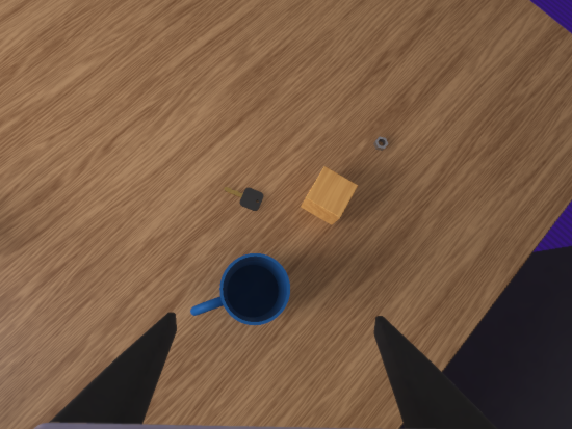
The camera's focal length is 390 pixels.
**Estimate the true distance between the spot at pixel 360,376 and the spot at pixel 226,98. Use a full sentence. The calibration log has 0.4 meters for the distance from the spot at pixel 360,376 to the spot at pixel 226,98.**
The 3D distance between the spot at pixel 360,376 and the spot at pixel 226,98 comes to 0.4 meters.

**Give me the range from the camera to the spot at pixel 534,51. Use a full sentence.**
The camera is separated from the spot at pixel 534,51 by 0.6 meters.

